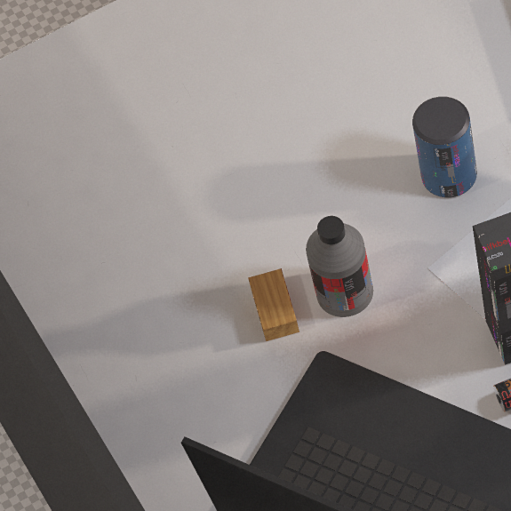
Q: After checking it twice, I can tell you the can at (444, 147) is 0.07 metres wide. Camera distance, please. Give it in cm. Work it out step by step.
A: Physical size = 7.0 cm (as stated)
Endpoints: (417, 151), (473, 142)
Size in pixels = sqrt((473 - 417)^2 + (151 - 142)^2) = 57 px
Focal length: about 2950 px
Distance from the camera = focal length * physical size / size in pixels = 2950 * 7.0 / 57 = 362.3 cm
